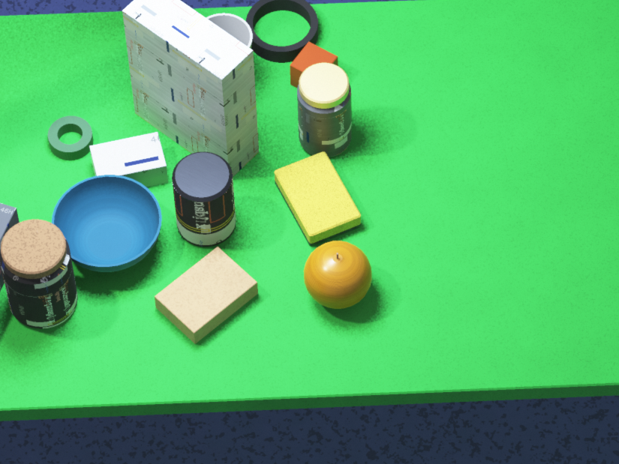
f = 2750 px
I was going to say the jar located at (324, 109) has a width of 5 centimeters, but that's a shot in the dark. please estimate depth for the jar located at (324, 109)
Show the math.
True span ≈ 6.5 cm
Opposite edges: (298, 110), (350, 109)
Span in pixels = √((350 − 298)² + (110 − 109)²) = 52 px
Distance from the camera = focal length × true span ÷ span in pixels = 2750 × 6.5 ÷ 52 = 343.8 cm
